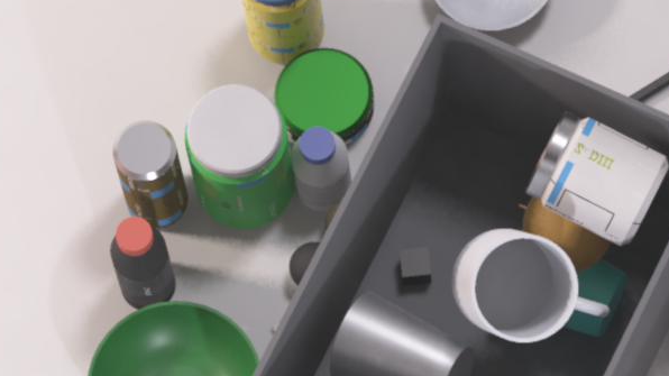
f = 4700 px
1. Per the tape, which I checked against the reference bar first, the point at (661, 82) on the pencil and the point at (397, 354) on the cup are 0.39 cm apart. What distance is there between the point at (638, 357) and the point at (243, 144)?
roughly 0.37 meters
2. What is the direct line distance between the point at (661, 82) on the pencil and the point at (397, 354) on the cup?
It looks closer to 0.39 meters, so I'd double-check that 0.39 cm.
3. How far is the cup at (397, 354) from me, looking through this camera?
roughly 3.84 meters
